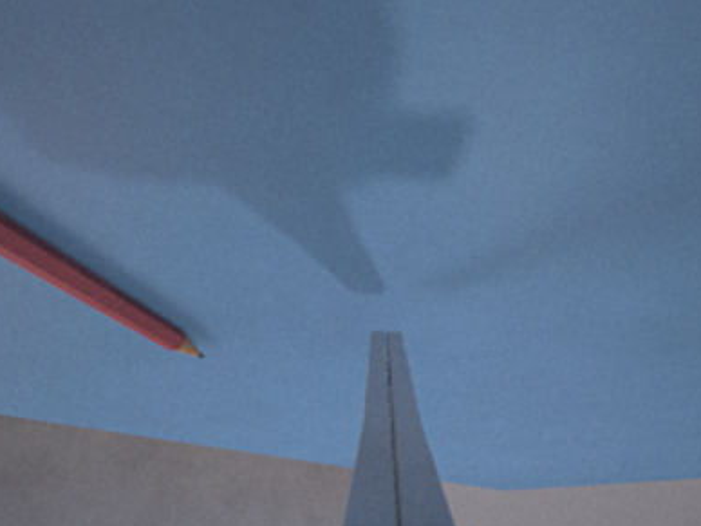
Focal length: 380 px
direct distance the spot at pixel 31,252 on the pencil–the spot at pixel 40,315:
69 mm
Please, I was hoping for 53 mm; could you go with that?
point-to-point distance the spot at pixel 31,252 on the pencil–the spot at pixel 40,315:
69 mm
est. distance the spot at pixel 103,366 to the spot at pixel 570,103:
252 mm
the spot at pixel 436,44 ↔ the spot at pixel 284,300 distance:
107 mm
